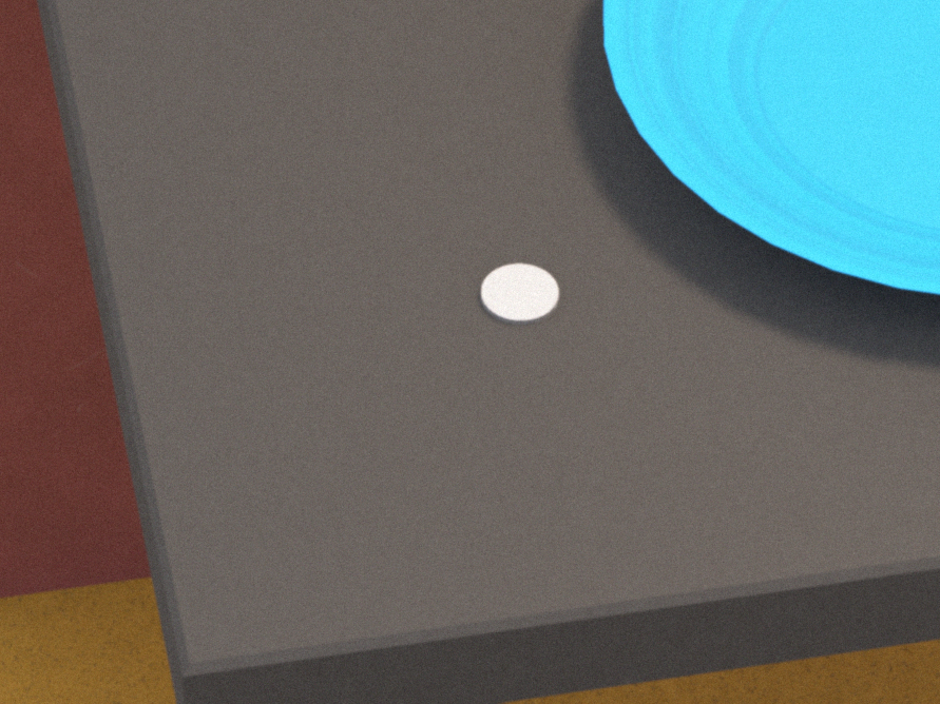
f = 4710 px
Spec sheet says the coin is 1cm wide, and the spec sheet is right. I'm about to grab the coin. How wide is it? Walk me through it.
Real span = 1.0 cm, as given
No estimate is needed, so the answer is 1.0 cm.
